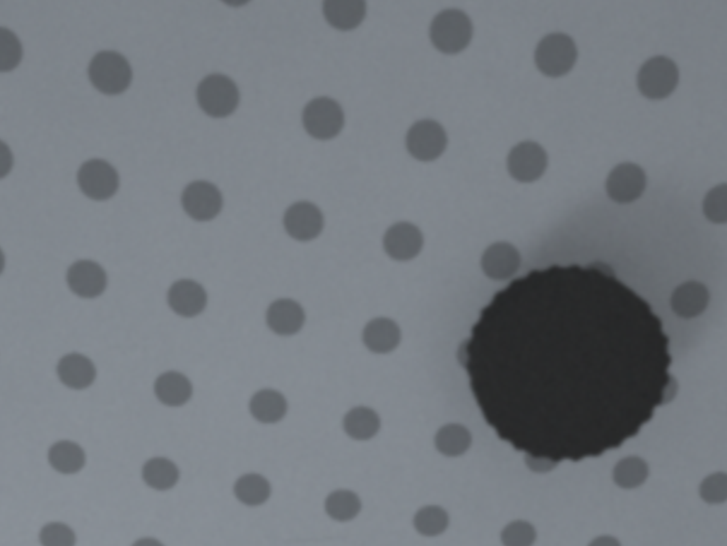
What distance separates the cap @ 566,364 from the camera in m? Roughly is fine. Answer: 0.2
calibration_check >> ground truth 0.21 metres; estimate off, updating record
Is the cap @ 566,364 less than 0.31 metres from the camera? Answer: Yes.
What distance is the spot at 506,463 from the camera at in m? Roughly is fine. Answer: 0.23
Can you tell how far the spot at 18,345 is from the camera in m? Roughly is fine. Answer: 0.22
